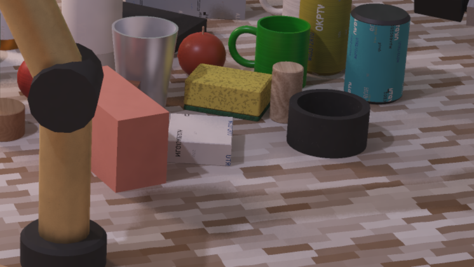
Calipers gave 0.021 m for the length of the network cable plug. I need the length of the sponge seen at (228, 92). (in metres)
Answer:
about 0.11 m
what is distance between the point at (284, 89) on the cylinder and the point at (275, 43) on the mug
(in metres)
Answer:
about 0.11 m
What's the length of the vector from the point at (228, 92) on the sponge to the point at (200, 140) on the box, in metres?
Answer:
about 0.14 m
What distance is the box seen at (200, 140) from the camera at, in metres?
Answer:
about 1.75 m
